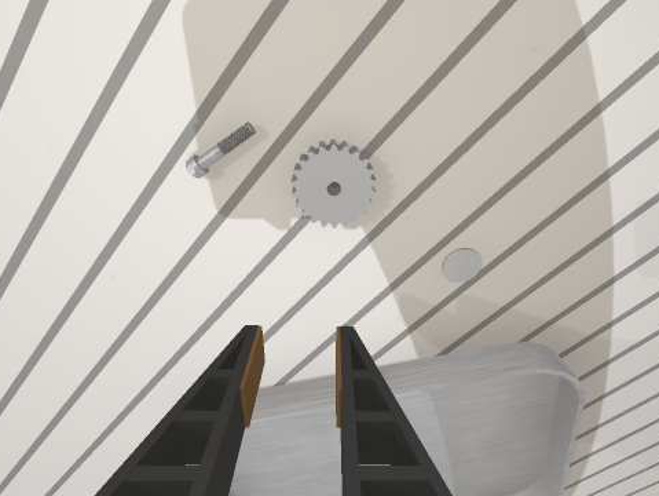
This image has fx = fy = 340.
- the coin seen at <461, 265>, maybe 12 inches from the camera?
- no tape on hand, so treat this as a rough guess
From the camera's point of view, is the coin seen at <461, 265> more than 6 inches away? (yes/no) Yes
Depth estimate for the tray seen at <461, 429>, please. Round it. 10 inches
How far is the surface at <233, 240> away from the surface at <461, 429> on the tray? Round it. 9 inches
